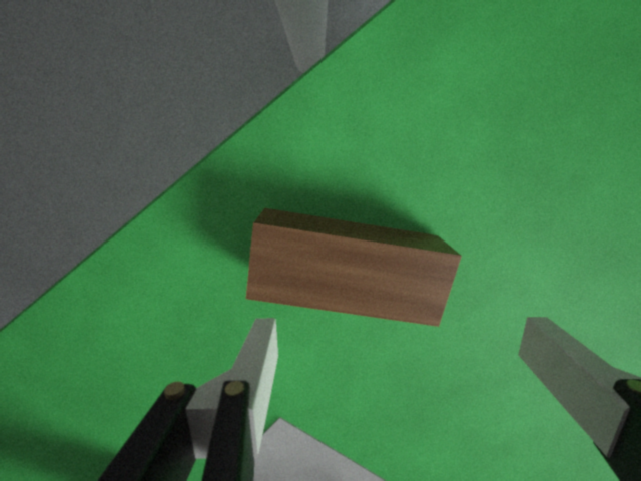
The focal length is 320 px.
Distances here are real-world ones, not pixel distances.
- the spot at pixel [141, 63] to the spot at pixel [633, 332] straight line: 127 cm
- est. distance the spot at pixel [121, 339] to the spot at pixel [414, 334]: 21 cm
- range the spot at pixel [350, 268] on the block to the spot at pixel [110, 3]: 125 cm
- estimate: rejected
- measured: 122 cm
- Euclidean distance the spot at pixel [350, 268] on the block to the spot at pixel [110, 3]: 122 cm
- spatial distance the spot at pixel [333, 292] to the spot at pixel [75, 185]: 128 cm
